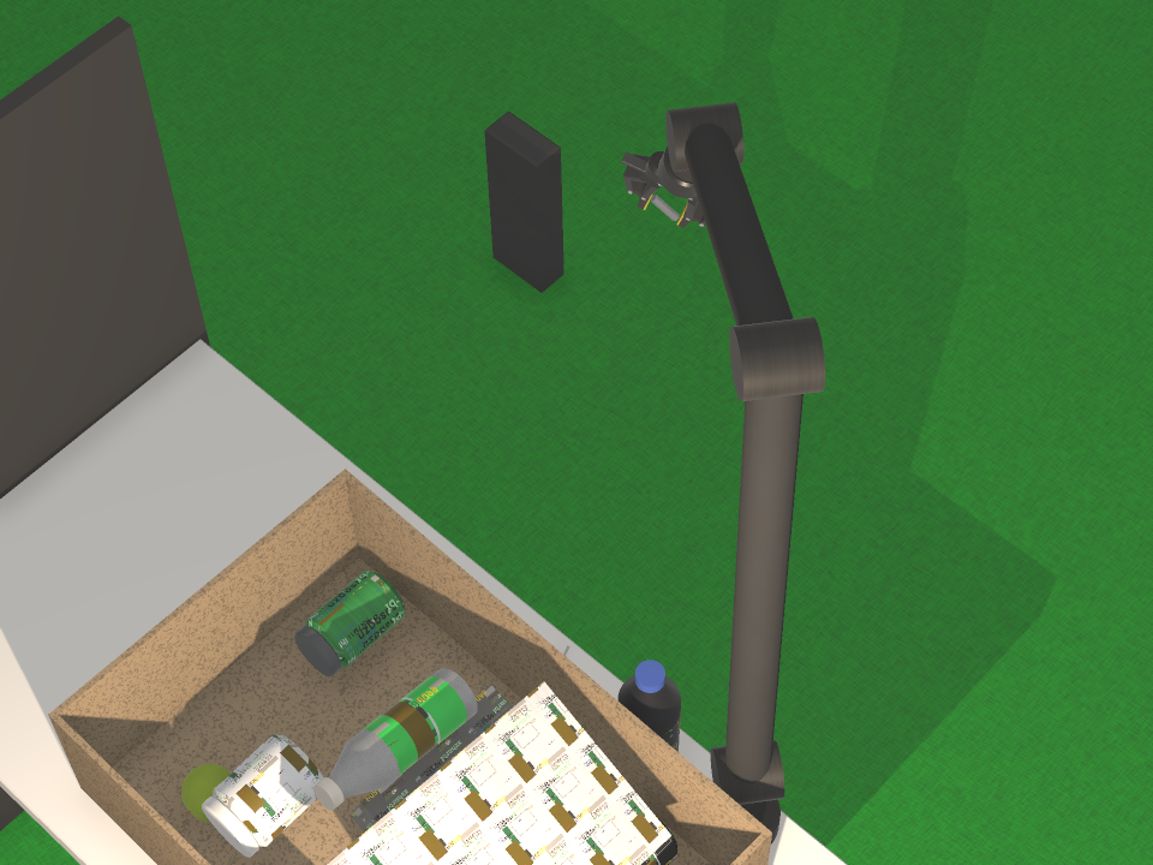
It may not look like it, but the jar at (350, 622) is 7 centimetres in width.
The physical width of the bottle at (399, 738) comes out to 6 centimetres.
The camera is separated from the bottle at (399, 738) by 246 centimetres.
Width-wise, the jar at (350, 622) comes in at 7 centimetres.
